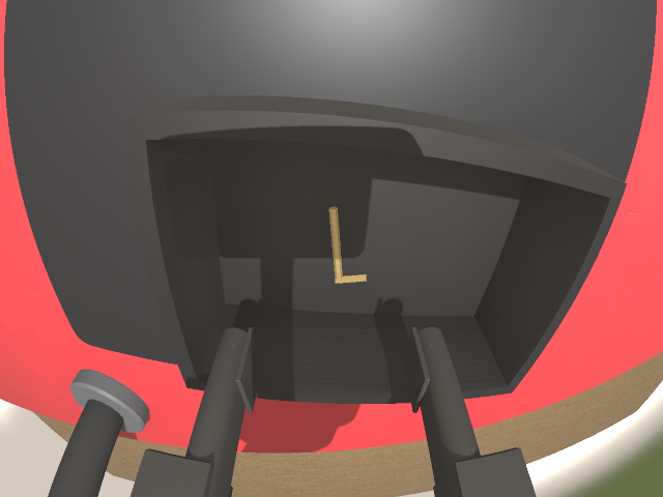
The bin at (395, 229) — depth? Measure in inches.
Maybe 6 in.
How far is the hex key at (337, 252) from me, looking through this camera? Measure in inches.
6.1 in from the camera.
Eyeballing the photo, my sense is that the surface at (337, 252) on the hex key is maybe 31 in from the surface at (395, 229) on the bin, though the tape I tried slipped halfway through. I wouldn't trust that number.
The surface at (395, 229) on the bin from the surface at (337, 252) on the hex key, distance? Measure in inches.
The distance is about 1.2 in.
